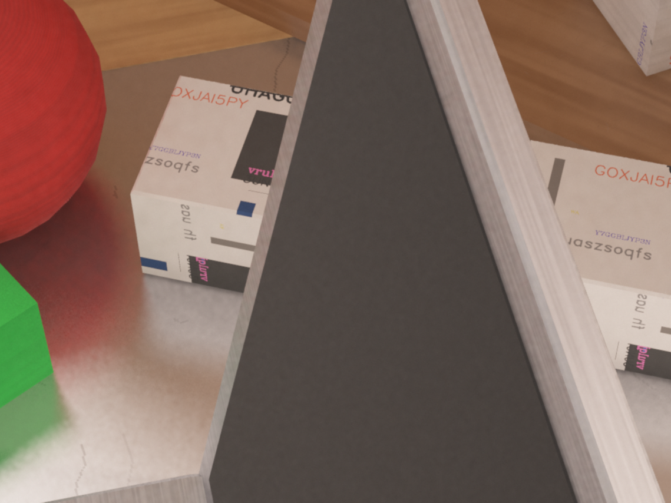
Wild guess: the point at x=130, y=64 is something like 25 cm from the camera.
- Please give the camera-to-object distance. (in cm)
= 58.2
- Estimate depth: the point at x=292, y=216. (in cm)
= 37.6
